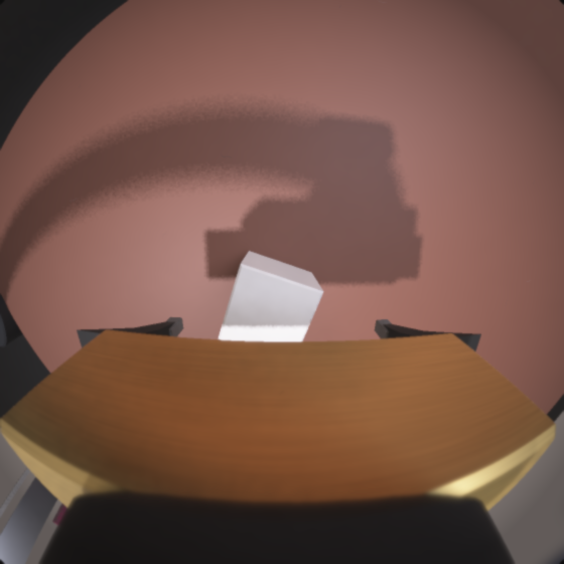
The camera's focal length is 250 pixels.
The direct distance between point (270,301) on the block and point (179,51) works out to 22.3 cm.
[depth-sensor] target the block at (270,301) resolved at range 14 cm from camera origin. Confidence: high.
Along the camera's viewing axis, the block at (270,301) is 14 cm out.
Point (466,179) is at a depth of 16.9 cm.
